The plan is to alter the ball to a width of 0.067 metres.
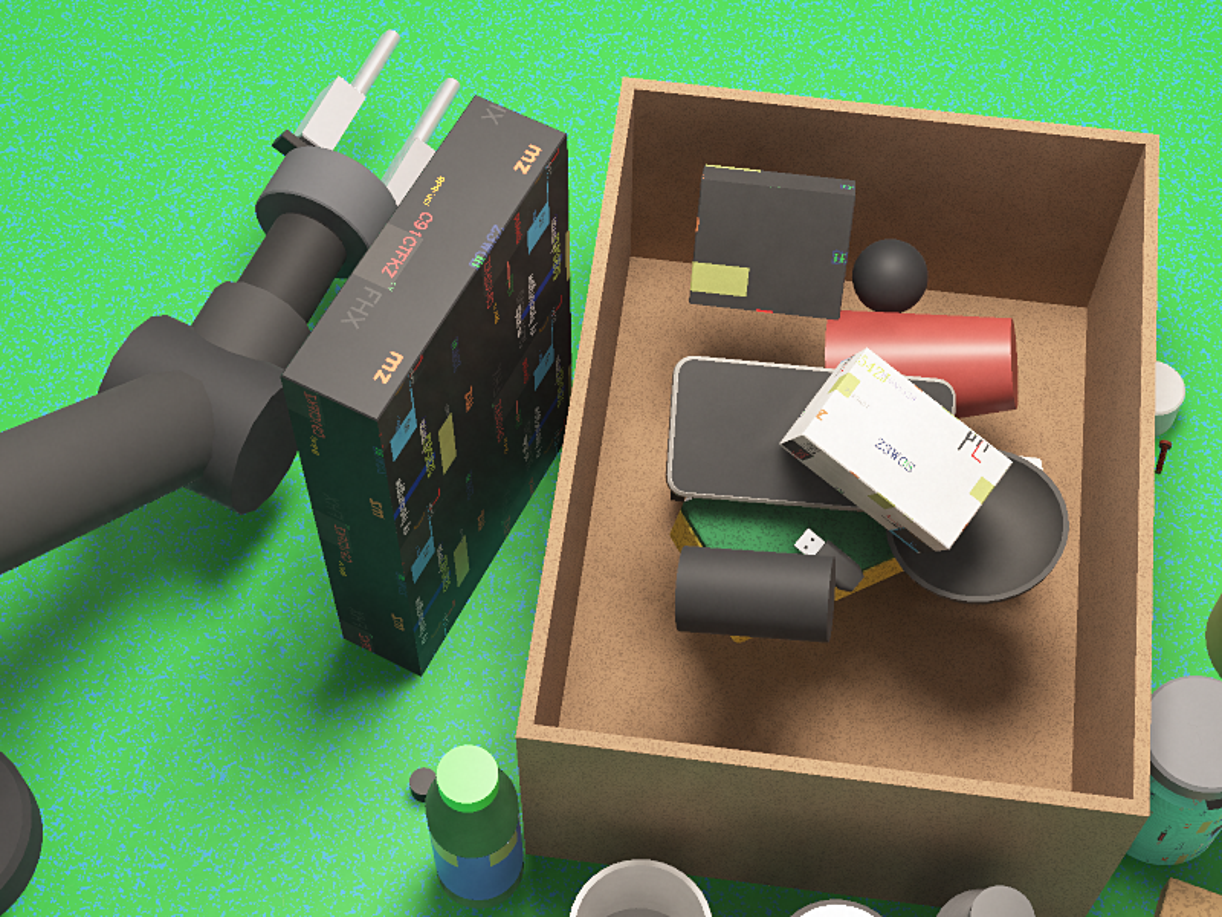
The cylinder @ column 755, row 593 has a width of 0.044 metres.
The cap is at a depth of 1.212 metres.
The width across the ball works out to 0.042 metres.
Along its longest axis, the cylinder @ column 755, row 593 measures 0.078 metres.
